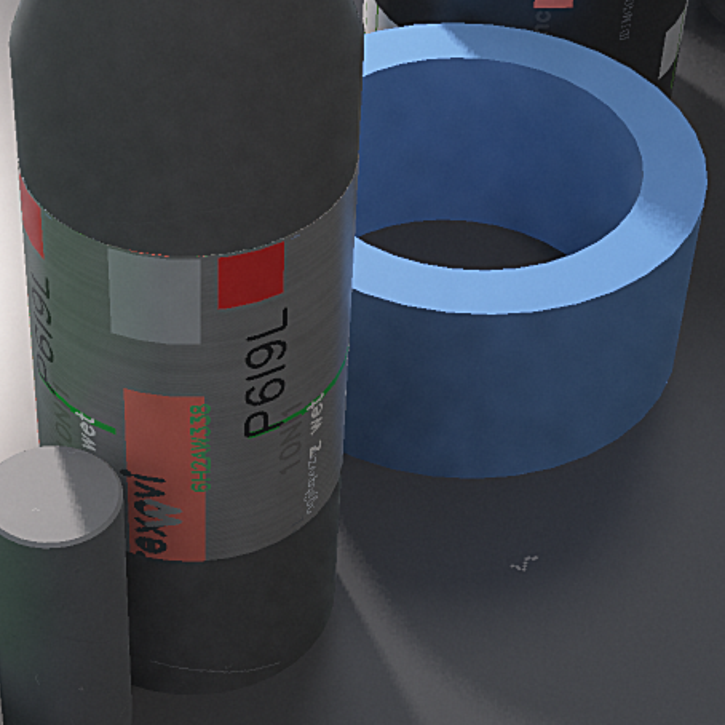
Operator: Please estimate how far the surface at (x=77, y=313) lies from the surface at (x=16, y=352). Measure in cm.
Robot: About 13.8 cm.
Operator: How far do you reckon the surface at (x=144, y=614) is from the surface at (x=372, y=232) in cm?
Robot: About 15.6 cm.
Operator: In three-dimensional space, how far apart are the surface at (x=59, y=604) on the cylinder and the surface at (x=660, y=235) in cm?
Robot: About 16.3 cm.
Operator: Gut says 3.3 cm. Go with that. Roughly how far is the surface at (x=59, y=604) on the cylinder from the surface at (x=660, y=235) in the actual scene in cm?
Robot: About 16.3 cm.
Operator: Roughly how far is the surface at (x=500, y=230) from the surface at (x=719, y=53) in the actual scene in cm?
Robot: About 9.8 cm.
